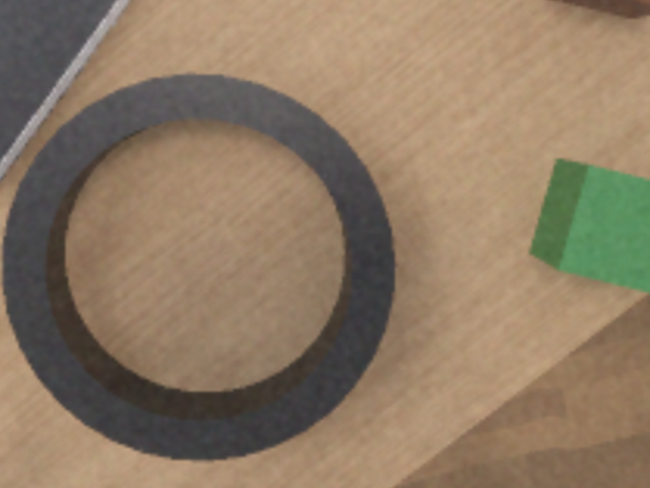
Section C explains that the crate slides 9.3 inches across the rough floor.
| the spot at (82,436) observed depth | 10.4 inches |
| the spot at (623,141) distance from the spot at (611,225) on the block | 1.4 inches |
